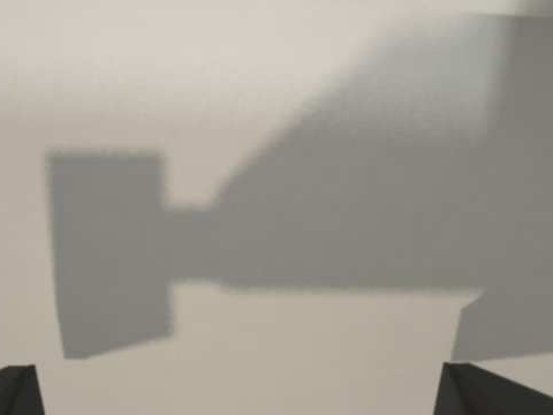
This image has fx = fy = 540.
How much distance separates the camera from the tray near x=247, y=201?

about 126 mm

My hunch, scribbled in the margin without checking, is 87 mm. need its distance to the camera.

about 126 mm

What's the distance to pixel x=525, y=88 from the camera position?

about 118 mm

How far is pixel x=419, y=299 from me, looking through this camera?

about 139 mm

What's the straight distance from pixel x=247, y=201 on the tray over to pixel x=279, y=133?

about 18 mm

